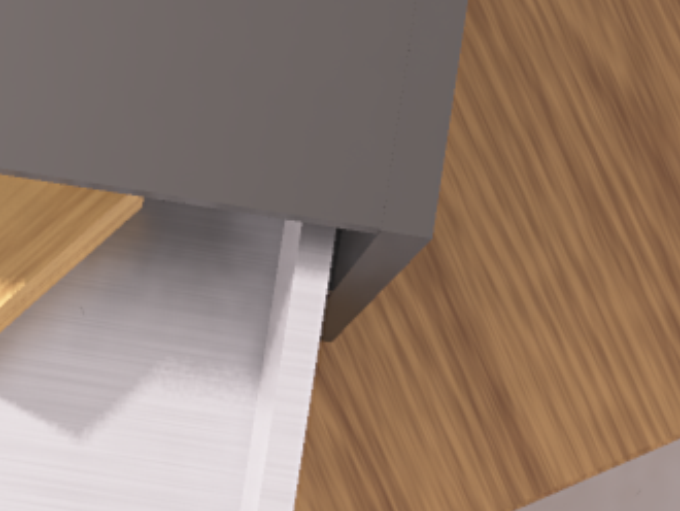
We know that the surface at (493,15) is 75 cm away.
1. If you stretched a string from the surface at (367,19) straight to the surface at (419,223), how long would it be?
roughly 3.5 cm
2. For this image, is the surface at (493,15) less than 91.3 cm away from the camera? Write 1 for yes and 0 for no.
1
